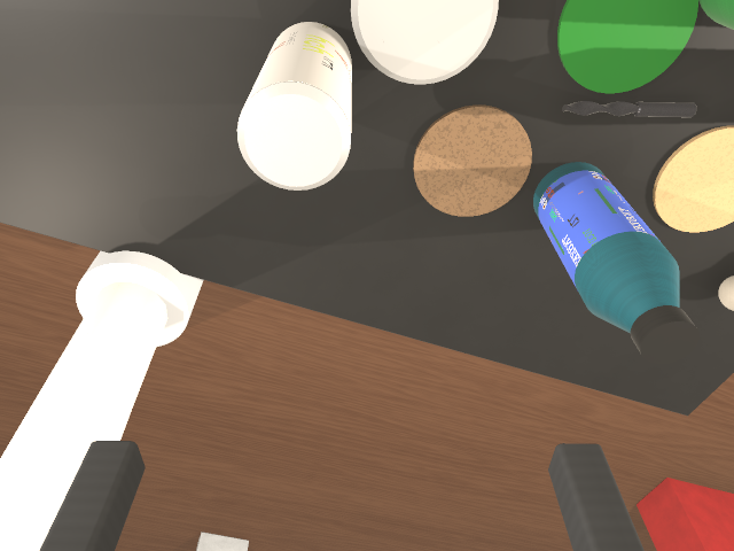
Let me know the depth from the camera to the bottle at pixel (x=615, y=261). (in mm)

318

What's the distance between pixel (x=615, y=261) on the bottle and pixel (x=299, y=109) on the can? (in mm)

196

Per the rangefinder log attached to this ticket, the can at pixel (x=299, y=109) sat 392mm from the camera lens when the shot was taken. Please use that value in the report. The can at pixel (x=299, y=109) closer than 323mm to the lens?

no

